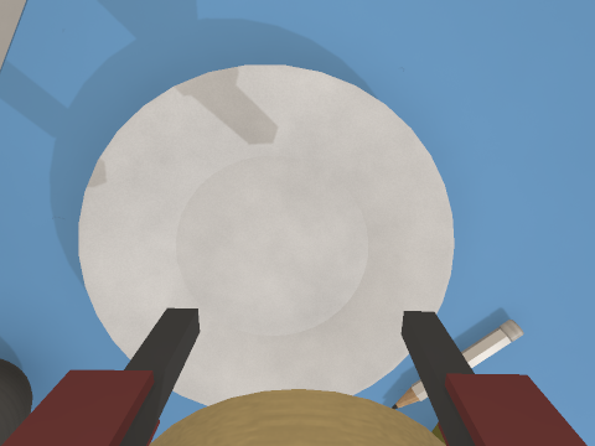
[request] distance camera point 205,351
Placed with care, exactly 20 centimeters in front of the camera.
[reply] 20 centimeters
